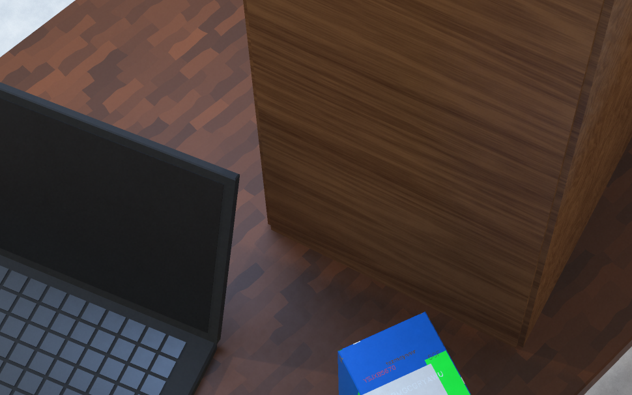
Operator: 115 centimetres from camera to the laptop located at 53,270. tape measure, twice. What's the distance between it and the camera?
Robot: 115 centimetres
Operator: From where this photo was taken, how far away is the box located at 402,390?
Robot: 92 centimetres
